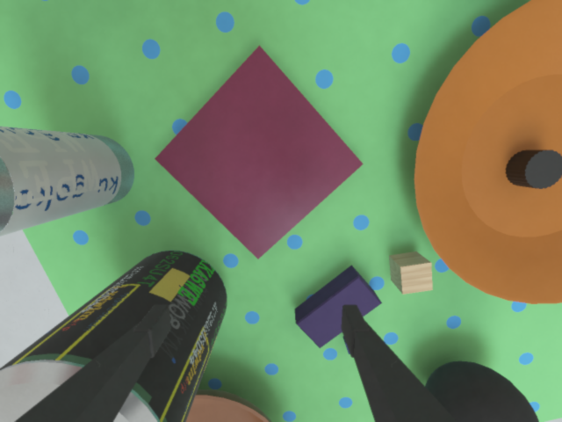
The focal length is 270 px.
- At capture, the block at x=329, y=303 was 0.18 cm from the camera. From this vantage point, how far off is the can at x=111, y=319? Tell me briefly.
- Approximately 0.111 m.
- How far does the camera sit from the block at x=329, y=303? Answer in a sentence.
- It looks closer to 0.178 m, so I'd double-check that 0.18 cm.
